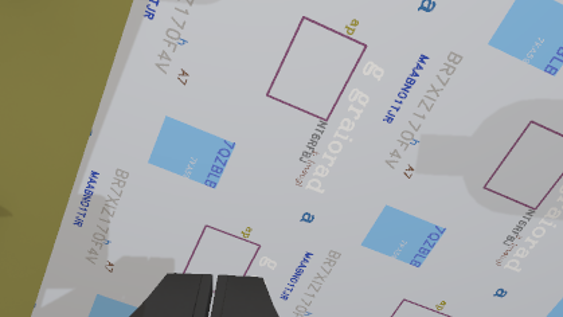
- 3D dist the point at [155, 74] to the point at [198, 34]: 2 centimeters
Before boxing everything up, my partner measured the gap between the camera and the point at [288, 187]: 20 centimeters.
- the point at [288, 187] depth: 20 centimeters
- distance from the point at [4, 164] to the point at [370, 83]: 14 centimeters
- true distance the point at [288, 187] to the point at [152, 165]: 5 centimeters
